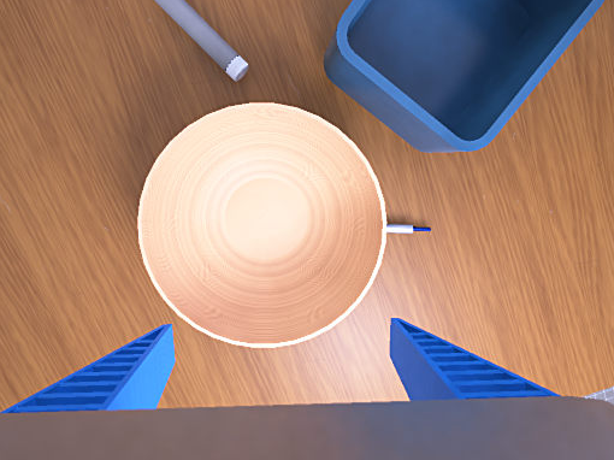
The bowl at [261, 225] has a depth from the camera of 373 millimeters.
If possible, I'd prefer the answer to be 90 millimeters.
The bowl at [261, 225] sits 373 millimeters from the camera.
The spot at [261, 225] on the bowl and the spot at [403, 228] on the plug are 130 millimeters apart.
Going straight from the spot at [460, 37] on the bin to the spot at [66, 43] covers 335 millimeters.
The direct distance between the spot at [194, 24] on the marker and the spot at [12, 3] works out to 155 millimeters.
